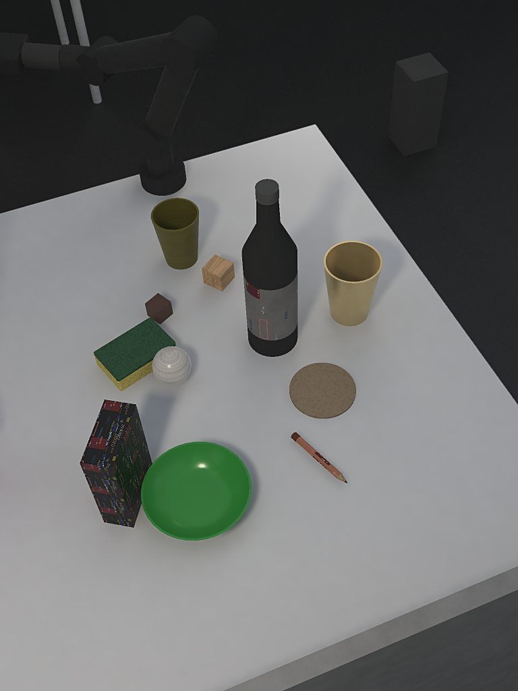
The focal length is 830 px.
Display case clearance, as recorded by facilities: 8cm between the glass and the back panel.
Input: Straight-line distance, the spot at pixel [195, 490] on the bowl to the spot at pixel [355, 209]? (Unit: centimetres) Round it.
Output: 60
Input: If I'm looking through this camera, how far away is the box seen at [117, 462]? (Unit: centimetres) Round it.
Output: 97
